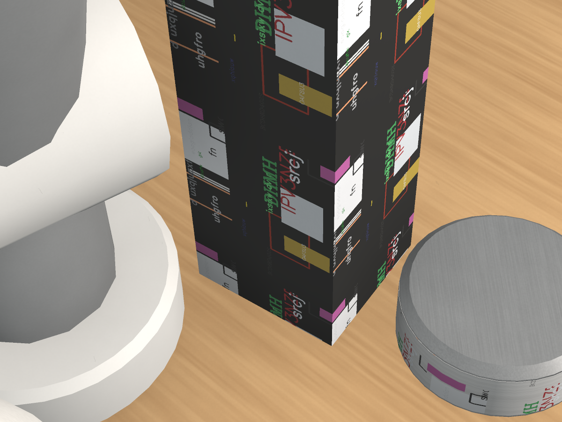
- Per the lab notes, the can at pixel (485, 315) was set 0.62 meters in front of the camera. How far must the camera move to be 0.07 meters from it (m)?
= 0.55
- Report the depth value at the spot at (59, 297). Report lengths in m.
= 0.596
